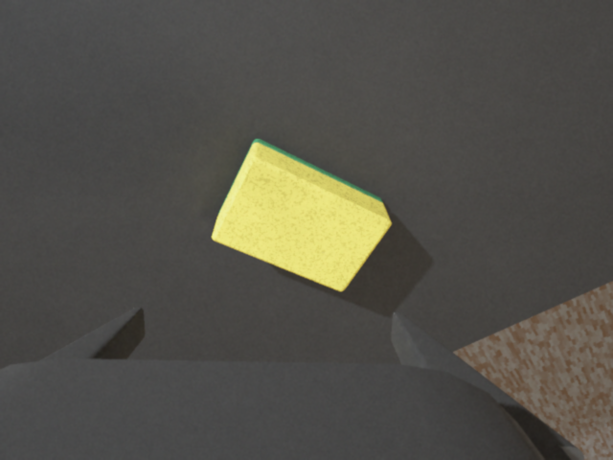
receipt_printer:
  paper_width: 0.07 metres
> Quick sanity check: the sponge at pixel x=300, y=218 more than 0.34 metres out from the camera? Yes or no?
No.
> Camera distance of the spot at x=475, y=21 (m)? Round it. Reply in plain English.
That's 0.22 metres.
